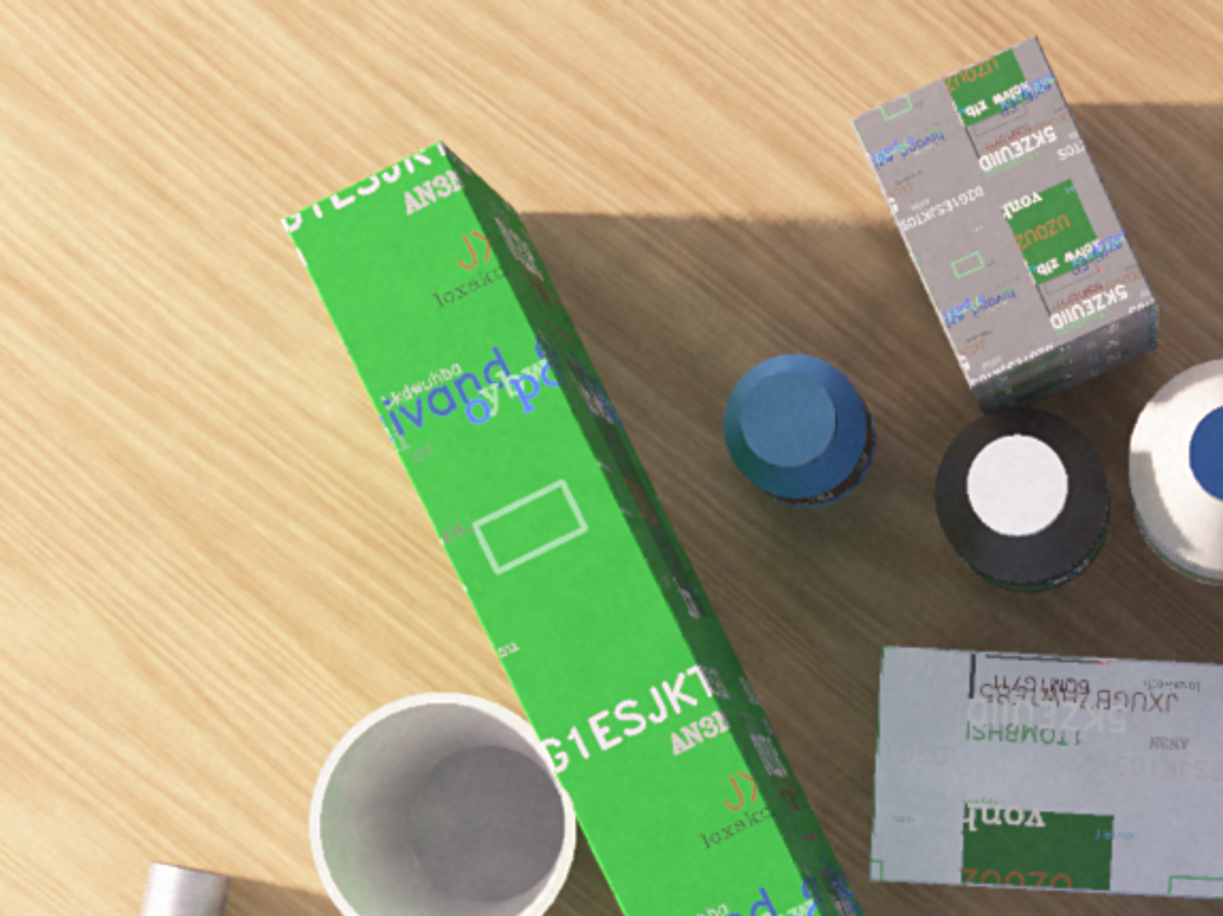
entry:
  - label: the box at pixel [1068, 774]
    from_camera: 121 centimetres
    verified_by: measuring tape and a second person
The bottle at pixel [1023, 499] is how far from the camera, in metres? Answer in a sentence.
The z-distance from the camera to the bottle at pixel [1023, 499] is 1.15 m.
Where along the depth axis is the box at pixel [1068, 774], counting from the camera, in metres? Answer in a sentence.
The depth at the box at pixel [1068, 774] is 1.21 m.
